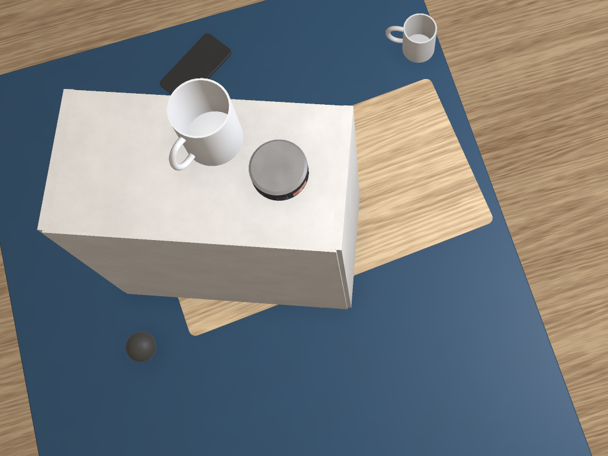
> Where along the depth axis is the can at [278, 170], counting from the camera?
1.27 m.
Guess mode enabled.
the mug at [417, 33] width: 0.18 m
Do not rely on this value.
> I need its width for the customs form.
0.09 m.
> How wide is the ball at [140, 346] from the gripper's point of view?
0.06 m.
